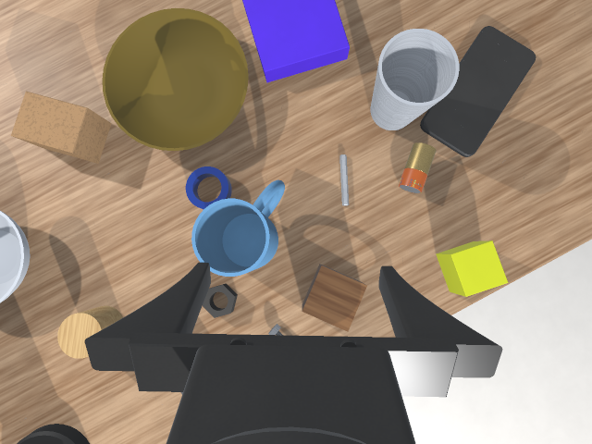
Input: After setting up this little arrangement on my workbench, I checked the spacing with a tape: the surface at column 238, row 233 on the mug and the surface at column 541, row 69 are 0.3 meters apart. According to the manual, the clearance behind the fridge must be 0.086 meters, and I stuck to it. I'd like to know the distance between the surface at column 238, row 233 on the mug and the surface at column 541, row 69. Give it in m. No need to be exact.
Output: 0.3 meters
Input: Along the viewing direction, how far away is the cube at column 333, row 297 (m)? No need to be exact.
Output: roughly 0.28 meters
